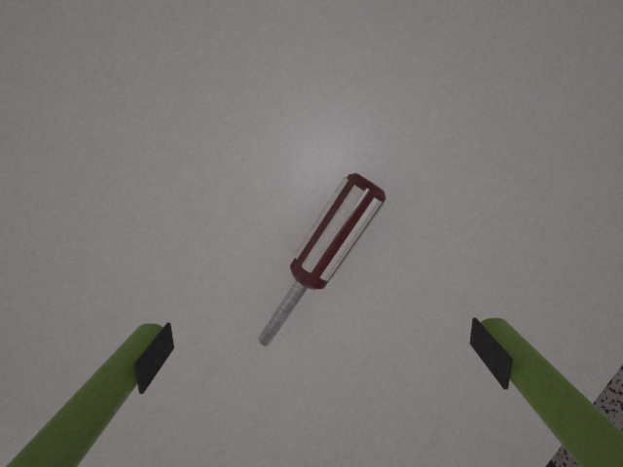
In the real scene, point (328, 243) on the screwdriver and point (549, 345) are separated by 0.162 m, point to point.
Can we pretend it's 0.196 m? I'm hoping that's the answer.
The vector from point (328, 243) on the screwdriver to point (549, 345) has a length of 0.162 m.
